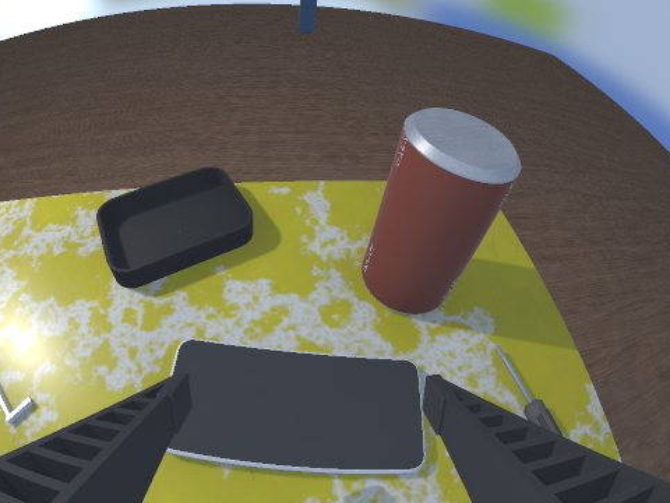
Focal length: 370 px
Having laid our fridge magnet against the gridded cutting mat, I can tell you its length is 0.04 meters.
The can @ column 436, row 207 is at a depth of 0.175 meters.
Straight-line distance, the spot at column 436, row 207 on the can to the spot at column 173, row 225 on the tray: 0.195 meters.
